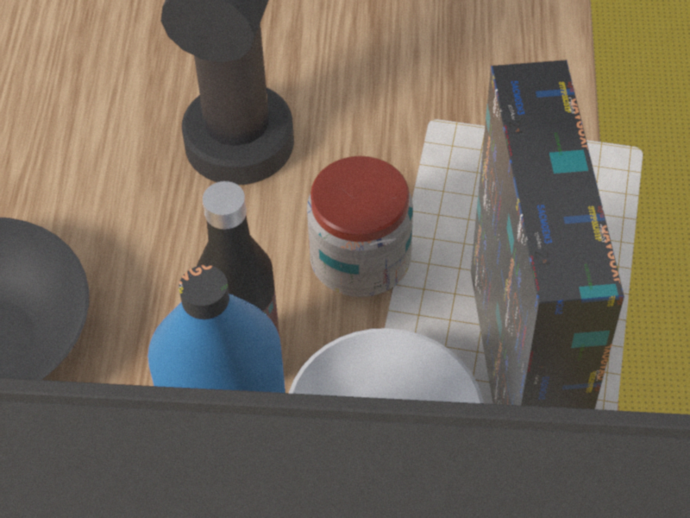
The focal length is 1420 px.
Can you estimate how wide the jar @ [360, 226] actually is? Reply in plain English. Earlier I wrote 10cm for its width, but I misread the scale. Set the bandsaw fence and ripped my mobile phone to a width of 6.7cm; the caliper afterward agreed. About 8.7cm.
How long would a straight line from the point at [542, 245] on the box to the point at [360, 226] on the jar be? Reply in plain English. That's roughly 25.4cm.
